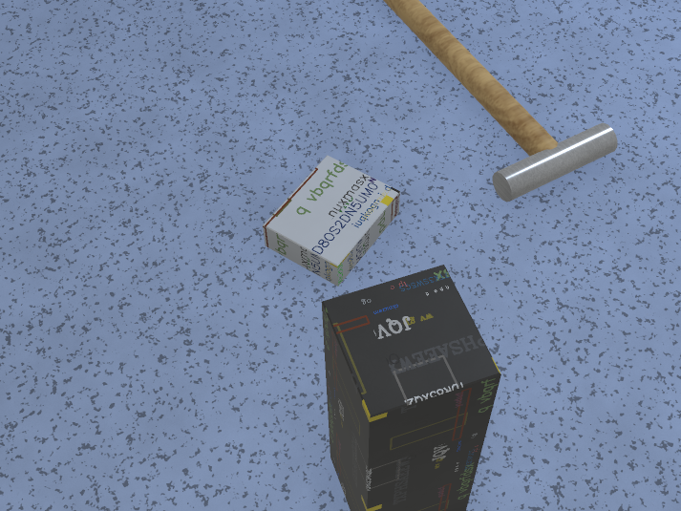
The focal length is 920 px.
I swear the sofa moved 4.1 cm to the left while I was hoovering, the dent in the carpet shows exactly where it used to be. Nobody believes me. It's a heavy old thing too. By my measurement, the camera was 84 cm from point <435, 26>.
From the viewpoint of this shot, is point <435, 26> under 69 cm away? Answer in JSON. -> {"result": false}
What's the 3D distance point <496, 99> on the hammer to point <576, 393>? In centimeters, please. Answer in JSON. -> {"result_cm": 27.1}
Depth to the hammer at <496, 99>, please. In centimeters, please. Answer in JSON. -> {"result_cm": 78.6}
